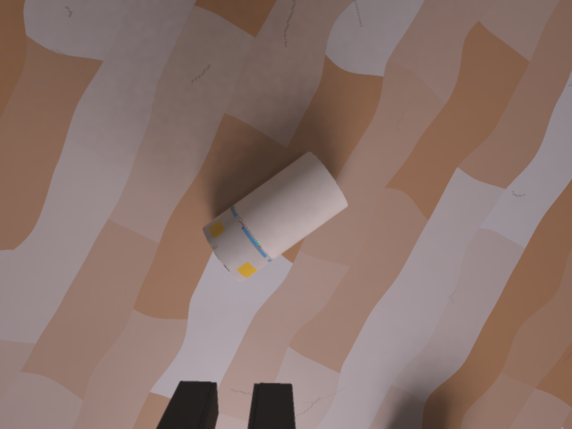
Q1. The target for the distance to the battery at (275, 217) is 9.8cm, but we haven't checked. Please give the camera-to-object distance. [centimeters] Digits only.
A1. 13.3

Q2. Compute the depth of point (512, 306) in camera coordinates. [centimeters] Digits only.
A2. 18

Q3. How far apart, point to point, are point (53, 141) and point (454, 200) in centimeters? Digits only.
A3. 16.6

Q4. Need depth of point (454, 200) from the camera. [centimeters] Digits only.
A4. 16.8

